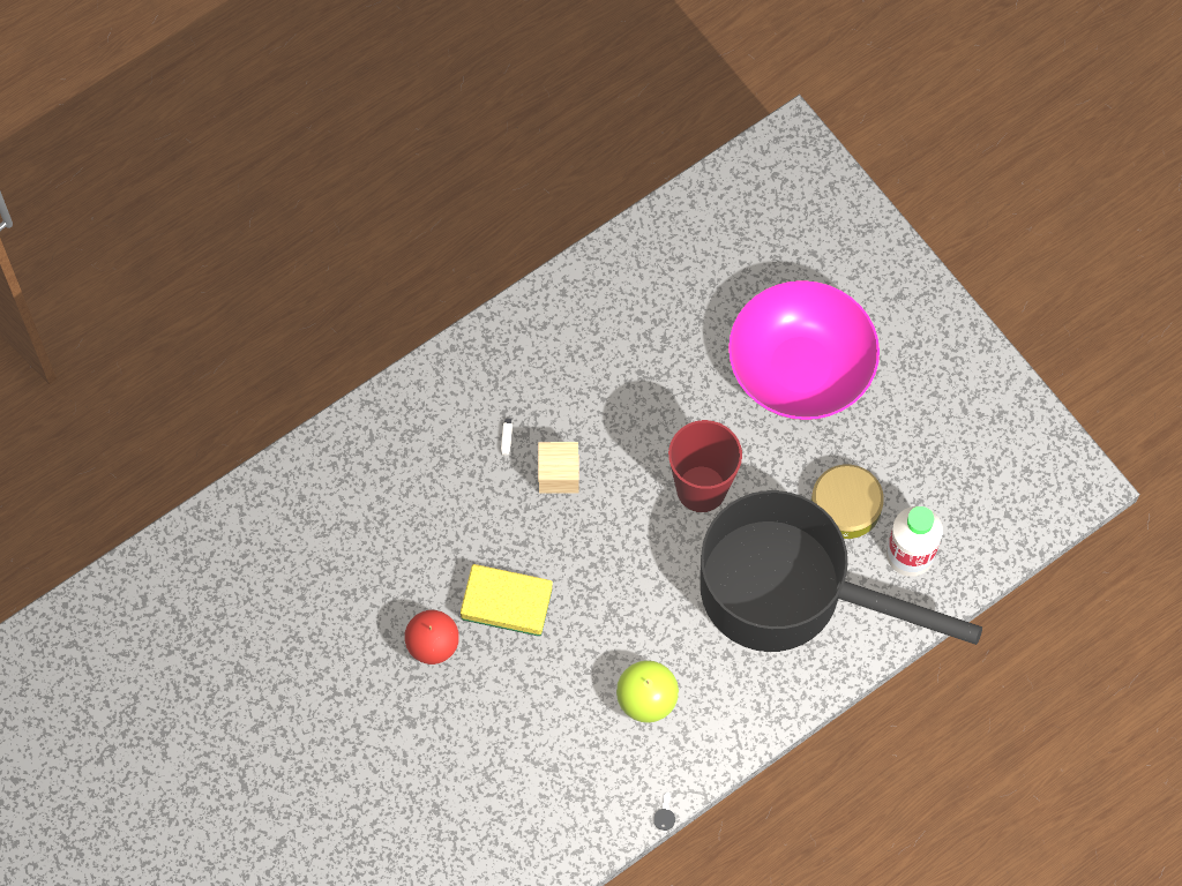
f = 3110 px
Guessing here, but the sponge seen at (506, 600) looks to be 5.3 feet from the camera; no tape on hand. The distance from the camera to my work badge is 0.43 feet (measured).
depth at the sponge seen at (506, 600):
11.9 feet.
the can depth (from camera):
12.1 feet.
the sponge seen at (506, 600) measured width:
0.2 feet.
